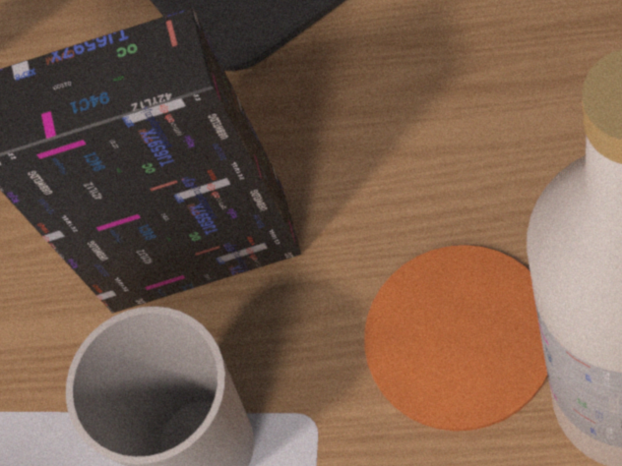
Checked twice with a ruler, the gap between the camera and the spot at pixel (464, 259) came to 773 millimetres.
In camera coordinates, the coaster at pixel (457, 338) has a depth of 759 millimetres.
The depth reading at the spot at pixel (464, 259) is 773 millimetres.
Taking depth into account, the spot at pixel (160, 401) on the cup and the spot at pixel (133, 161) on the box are 139 millimetres apart.
